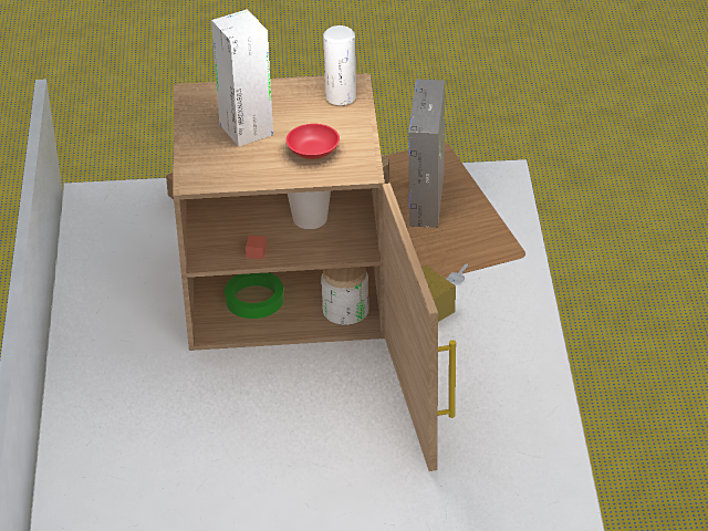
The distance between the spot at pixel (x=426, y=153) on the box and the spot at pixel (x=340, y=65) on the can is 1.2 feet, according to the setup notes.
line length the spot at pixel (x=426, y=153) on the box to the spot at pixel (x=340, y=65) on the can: 1.2 feet
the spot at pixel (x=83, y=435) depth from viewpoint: 12.7 feet
